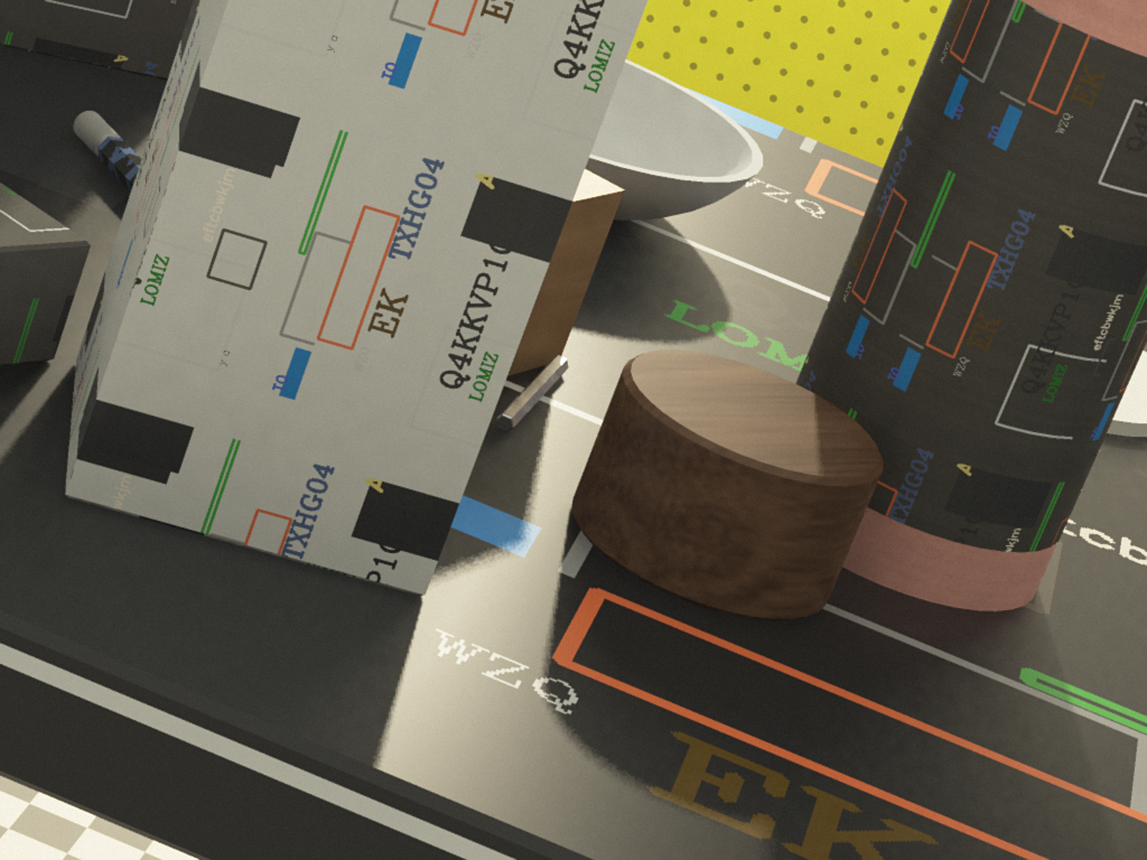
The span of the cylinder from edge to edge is 5.7 cm.
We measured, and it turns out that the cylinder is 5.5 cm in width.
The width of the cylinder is 5.5 cm.
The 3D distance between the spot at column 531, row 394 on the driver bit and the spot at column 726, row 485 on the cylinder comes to 8.5 cm.
